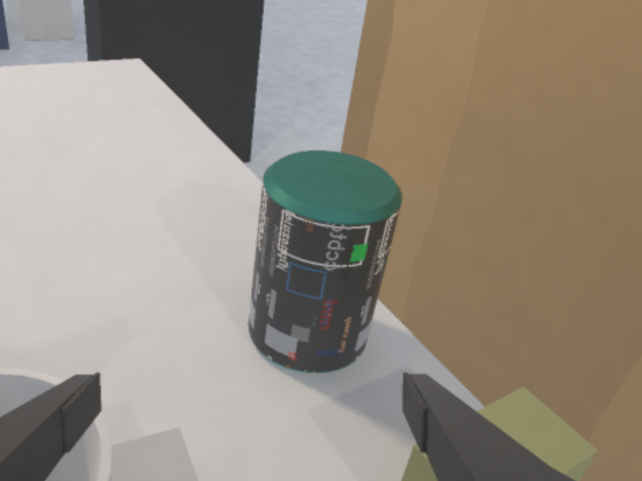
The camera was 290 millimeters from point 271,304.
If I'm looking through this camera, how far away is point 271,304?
290 millimeters.

